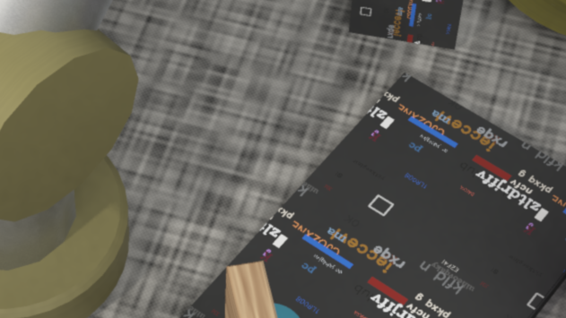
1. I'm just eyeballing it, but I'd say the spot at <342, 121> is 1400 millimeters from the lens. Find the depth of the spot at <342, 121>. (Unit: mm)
about 1125 millimeters
